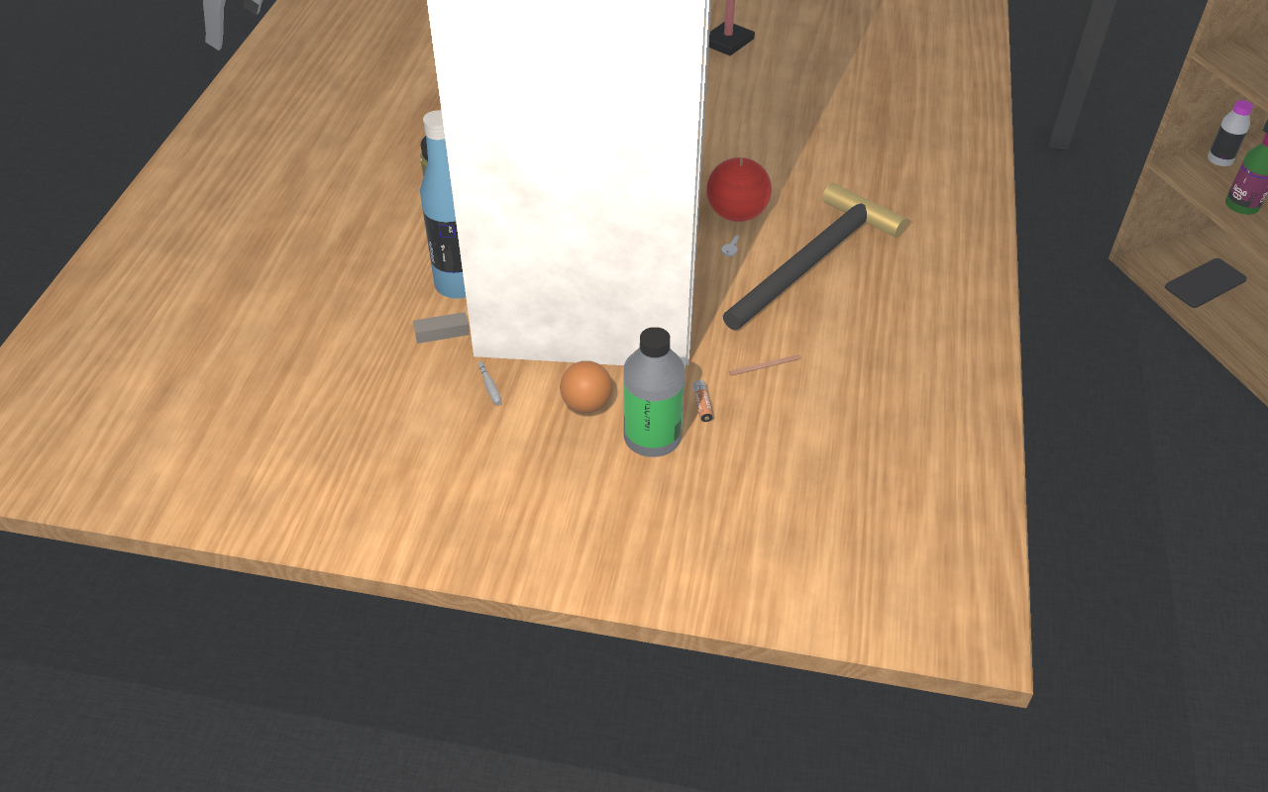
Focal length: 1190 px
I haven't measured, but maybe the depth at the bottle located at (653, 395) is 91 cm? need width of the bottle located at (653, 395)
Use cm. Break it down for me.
Distance from the camera ≈ 119.1 cm
Endpoints: (623, 392), (683, 392)
Size in pixels = 683 − 623 = 60 px
Actual size = distance from the camera × size in pixels / focal length = 119.1 × 60 / 1190 = 6.0 cm
